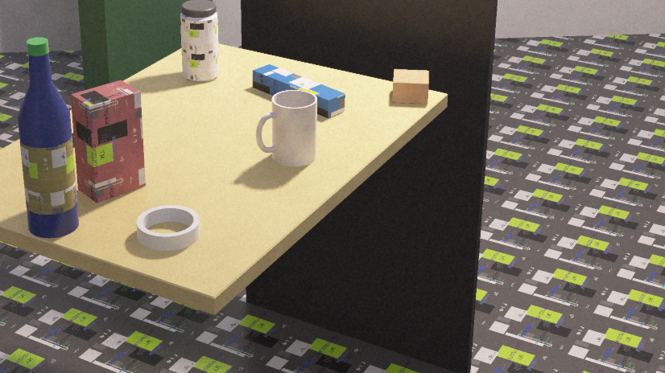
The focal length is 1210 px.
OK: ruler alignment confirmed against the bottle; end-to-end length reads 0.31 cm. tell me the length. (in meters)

That 0.31 cm doesn't fit this picture. I'd estimate 0.31 m.

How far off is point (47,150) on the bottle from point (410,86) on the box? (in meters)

I get 0.76 m.

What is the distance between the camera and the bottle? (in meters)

1.75 m or so.

